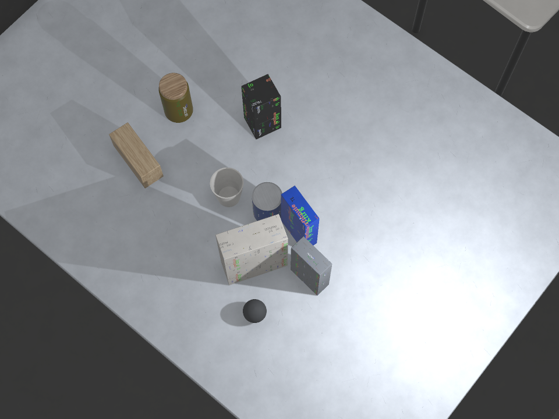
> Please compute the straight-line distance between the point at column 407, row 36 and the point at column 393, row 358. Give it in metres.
Around 0.88m.
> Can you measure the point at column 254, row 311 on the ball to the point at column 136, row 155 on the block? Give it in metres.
Around 0.49m.
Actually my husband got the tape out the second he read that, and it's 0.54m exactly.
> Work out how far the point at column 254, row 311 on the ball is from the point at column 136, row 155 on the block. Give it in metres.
0.54m.
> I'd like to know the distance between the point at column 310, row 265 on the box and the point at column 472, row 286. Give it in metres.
Around 0.47m.
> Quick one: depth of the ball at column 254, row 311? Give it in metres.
Around 2.38m.
